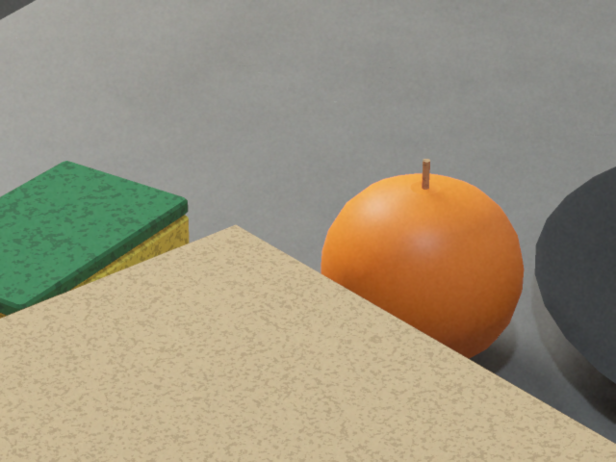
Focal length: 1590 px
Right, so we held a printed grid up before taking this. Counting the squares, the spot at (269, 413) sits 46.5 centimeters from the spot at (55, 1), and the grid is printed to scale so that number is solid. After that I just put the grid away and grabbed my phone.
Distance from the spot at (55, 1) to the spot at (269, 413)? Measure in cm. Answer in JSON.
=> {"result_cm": 46.5}
